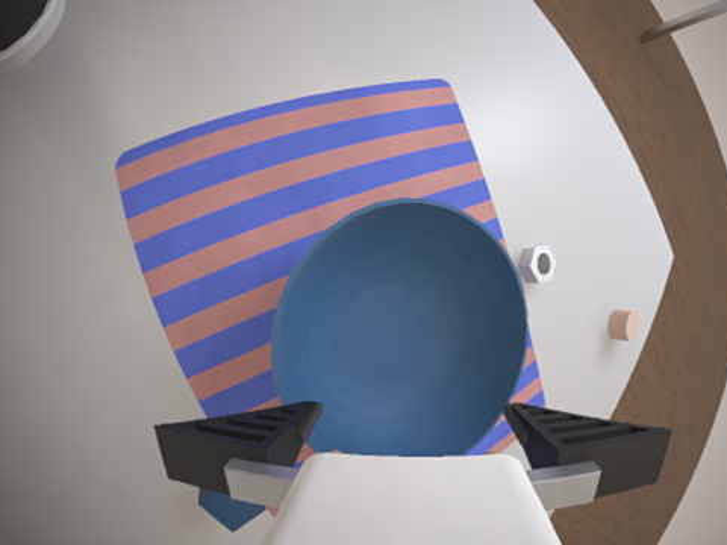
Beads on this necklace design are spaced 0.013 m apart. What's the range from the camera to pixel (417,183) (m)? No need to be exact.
approximately 0.26 m
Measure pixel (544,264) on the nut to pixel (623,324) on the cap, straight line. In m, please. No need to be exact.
approximately 0.16 m
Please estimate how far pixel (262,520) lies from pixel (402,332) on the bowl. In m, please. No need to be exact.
approximately 0.18 m
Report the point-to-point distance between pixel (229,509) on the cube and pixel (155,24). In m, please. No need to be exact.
approximately 0.34 m
